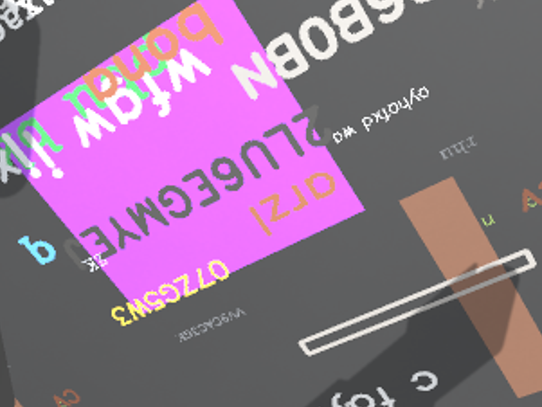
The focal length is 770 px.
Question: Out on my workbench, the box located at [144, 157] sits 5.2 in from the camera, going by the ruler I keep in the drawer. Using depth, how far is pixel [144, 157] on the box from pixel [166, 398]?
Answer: approx. 2.2 in

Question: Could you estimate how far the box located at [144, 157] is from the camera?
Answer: 5.2 in

